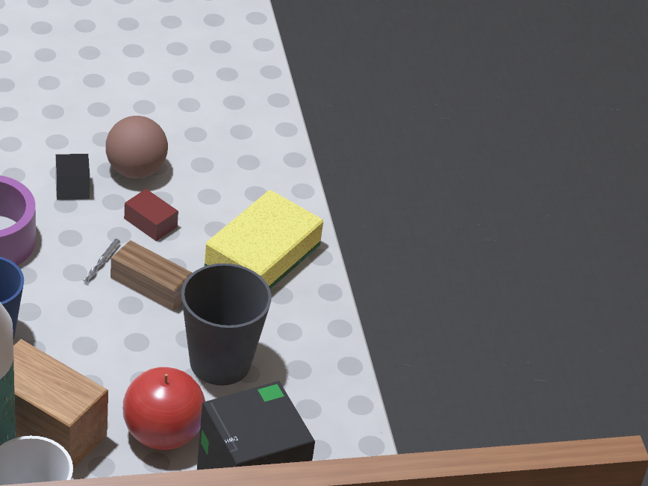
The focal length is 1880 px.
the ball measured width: 0.07 metres
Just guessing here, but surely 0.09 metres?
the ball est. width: 0.07 metres
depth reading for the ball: 1.96 metres
